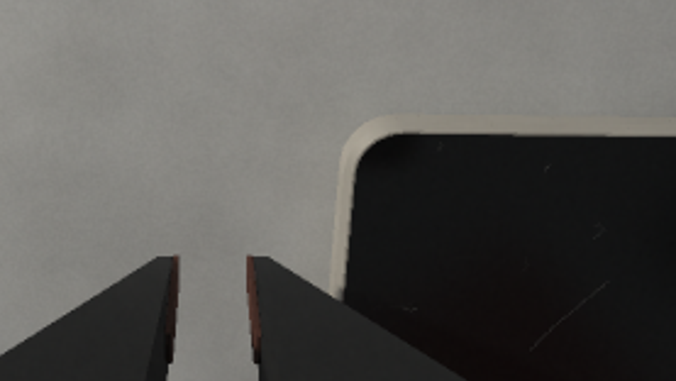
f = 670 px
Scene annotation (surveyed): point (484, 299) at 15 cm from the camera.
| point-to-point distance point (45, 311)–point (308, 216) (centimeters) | 6 |
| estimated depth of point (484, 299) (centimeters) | 15 |
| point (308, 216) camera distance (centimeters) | 14 |
